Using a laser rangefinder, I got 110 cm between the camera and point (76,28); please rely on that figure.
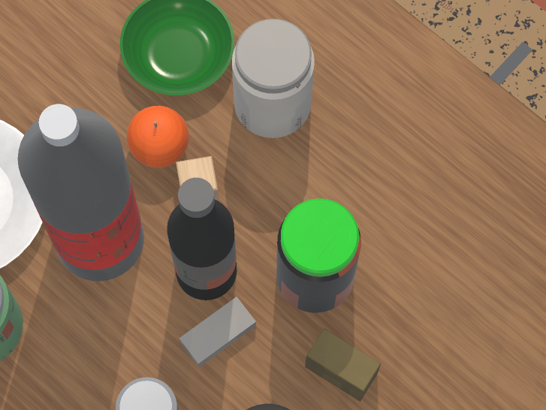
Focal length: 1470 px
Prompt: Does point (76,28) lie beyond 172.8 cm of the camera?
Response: Nope

